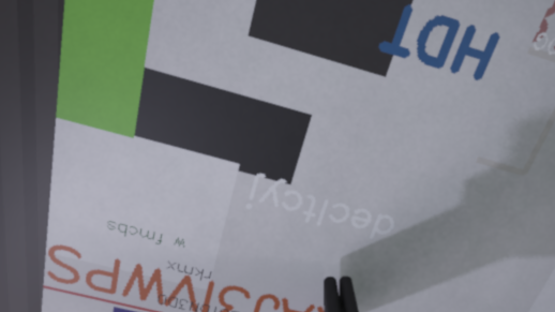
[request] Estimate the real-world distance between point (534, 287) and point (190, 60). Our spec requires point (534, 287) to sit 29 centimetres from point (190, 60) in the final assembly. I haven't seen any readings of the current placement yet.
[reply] approx. 12.2 centimetres
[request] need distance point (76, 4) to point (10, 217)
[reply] approx. 6.5 centimetres
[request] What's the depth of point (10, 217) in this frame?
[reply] approx. 11.6 centimetres
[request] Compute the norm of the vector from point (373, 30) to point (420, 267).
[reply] approx. 7.1 centimetres
